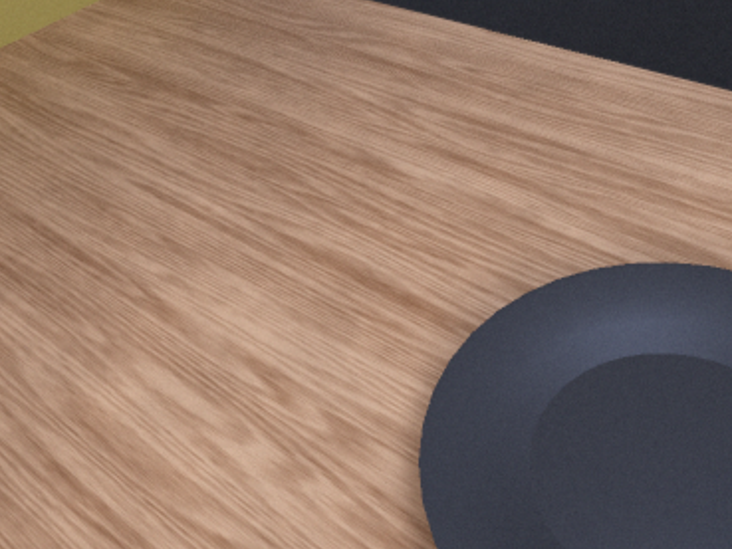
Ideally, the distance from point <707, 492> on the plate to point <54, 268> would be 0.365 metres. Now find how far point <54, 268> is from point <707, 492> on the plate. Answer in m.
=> Estimated: 0.432 metres.
